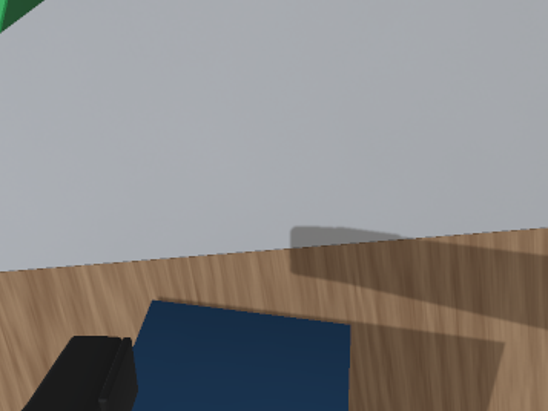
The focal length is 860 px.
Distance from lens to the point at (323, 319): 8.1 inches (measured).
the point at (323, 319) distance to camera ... 8.1 inches
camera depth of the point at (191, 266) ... 8 inches
